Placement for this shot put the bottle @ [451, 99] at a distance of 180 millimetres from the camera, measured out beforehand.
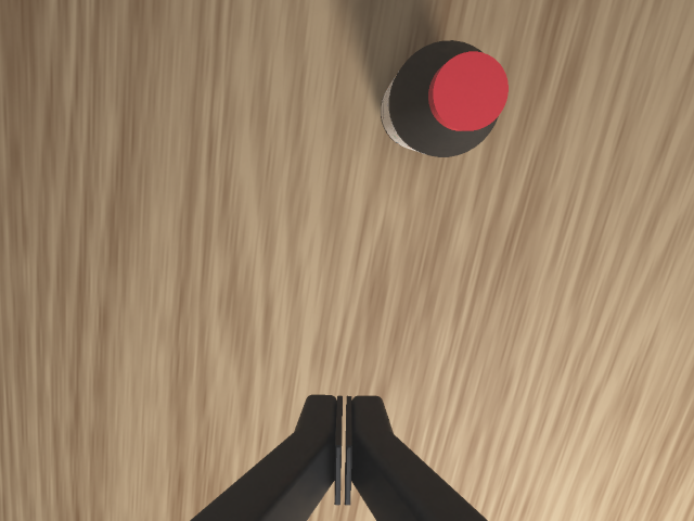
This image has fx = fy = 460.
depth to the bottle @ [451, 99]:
180 millimetres.
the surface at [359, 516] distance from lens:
447 millimetres.
